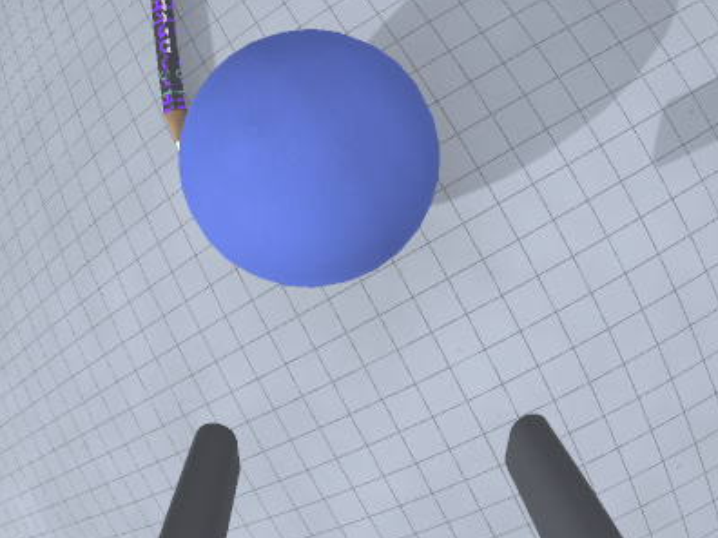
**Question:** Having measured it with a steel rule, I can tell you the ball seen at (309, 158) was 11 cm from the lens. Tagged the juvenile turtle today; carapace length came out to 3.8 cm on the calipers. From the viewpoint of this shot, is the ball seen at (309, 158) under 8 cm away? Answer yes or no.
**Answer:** no

